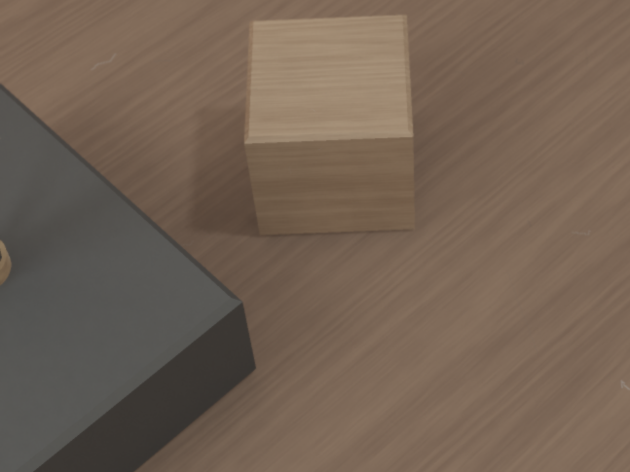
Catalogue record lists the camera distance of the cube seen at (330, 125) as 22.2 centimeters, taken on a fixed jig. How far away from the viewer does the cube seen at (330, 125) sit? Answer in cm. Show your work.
Distance = 22.2 cm (your figure)
Answer: 22.2 cm
